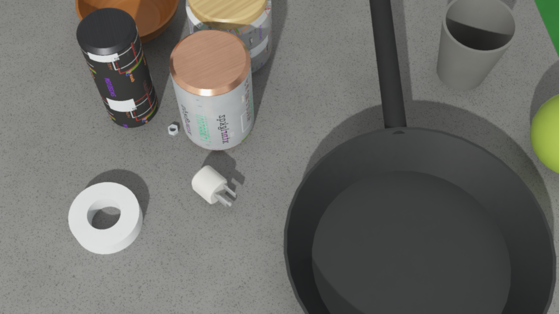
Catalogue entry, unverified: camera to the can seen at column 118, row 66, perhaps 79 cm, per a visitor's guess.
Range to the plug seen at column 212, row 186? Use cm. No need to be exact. 64 cm.
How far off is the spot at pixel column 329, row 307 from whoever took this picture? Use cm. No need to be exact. 62 cm.
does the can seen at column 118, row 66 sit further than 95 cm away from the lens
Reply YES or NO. NO.
